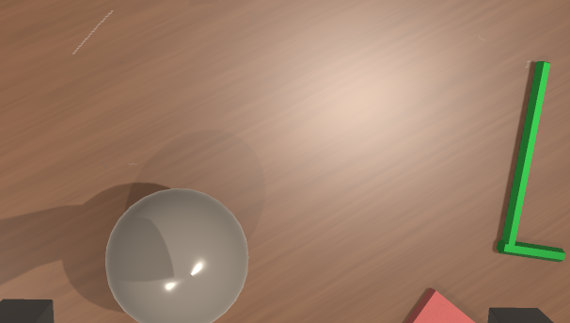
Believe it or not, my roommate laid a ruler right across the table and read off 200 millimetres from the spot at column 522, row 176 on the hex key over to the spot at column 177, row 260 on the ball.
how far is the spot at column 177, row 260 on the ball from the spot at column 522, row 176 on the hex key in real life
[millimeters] 200 millimetres
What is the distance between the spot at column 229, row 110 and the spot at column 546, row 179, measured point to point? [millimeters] 184 millimetres
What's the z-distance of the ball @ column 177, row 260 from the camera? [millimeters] 252 millimetres
